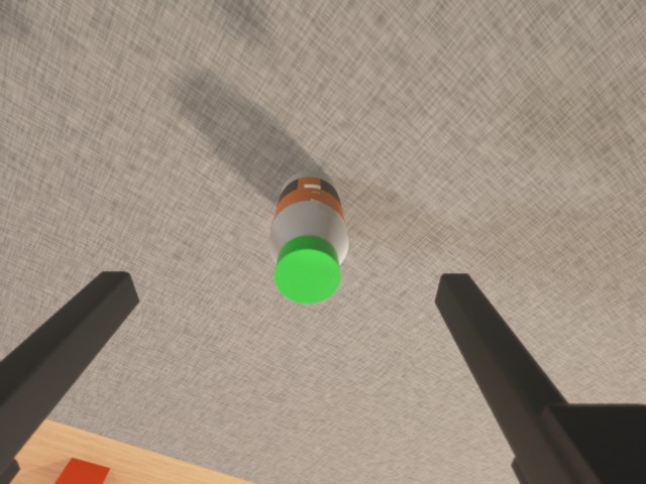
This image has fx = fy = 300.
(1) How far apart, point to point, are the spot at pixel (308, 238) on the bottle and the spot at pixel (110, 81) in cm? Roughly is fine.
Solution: ~16 centimetres
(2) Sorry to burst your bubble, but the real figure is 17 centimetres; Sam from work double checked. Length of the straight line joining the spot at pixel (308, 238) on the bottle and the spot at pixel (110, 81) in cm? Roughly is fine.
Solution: 17 centimetres
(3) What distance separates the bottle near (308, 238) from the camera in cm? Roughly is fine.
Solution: ~15 centimetres
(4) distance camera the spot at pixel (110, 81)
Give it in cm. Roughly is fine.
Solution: ~19 centimetres
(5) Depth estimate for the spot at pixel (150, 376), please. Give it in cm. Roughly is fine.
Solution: ~33 centimetres
